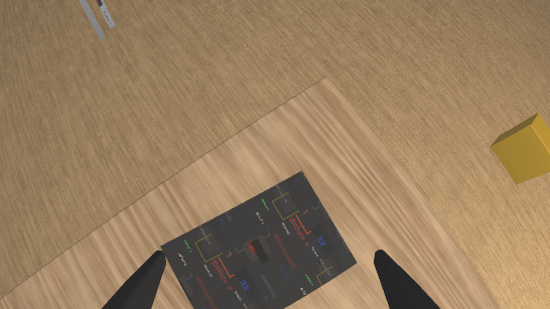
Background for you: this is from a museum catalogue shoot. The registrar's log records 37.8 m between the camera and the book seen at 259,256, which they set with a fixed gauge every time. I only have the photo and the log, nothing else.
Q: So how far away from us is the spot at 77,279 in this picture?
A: 35.5 centimeters
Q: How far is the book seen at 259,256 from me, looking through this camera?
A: That 37.8 m doesn't fit this picture. I'd estimate 37.8 centimeters.
